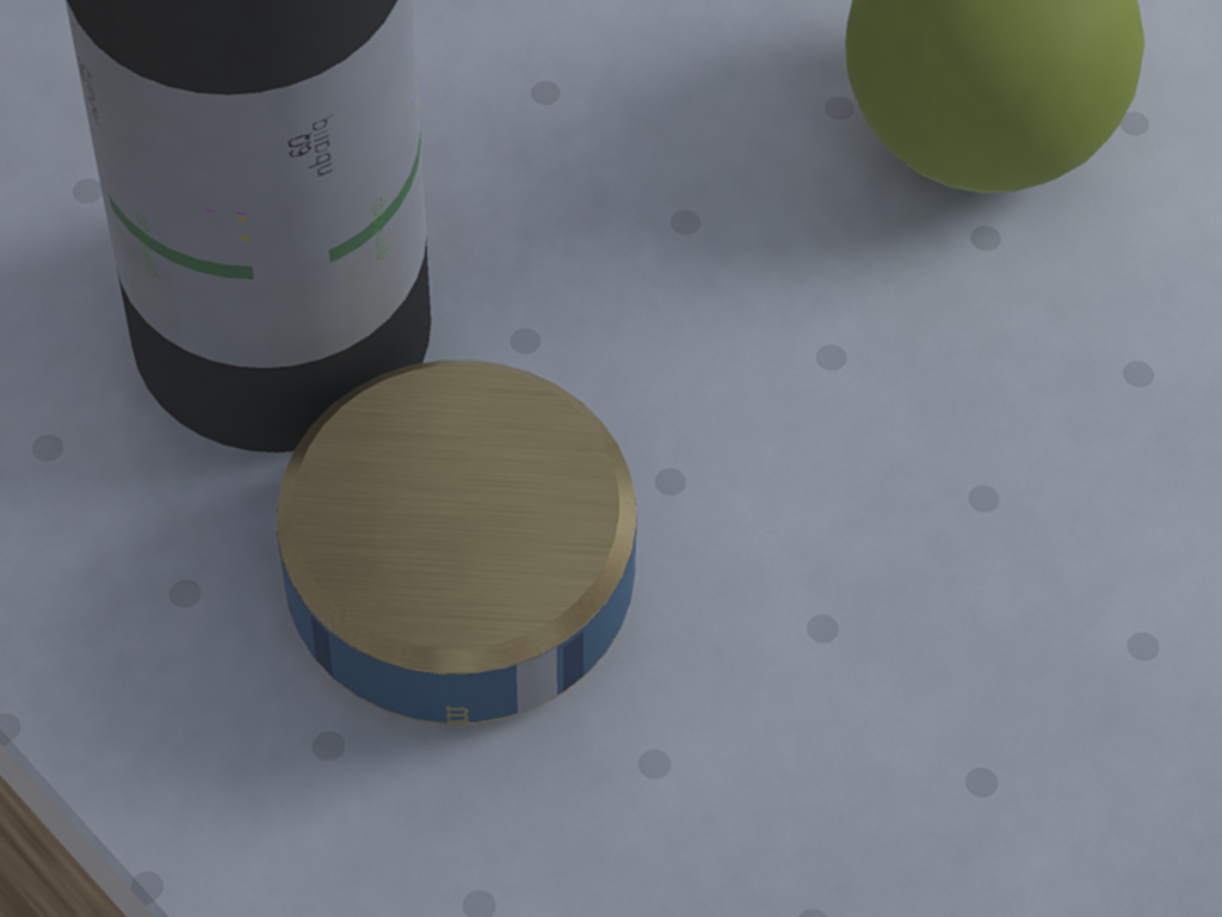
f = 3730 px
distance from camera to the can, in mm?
Approx. 872 millimetres.
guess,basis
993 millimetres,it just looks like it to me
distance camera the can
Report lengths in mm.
Approx. 872 millimetres.
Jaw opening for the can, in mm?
Approx. 84 millimetres.
